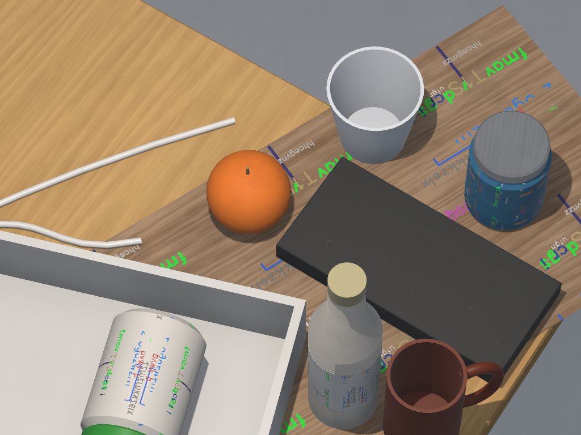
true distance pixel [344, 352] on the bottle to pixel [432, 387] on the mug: 0.16 meters
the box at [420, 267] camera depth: 2.13 meters
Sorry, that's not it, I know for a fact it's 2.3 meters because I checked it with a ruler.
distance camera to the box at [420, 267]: 2.3 meters
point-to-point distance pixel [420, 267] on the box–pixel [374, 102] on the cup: 0.19 meters
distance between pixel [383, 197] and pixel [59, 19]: 0.38 meters
